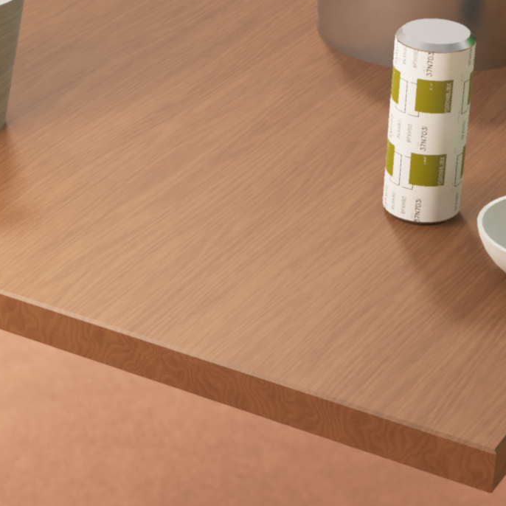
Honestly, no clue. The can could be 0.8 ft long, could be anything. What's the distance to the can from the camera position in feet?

4.2 ft

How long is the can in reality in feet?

0.5 ft

